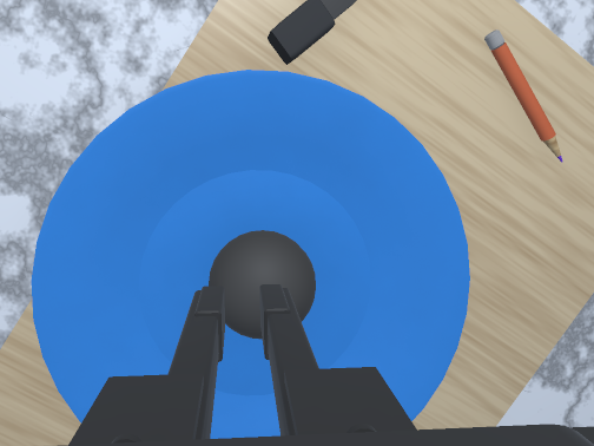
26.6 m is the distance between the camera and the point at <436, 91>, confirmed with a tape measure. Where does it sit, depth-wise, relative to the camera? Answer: I think there's been a mix-up: it looks like 26.6 centimetres, not 26.6 m.
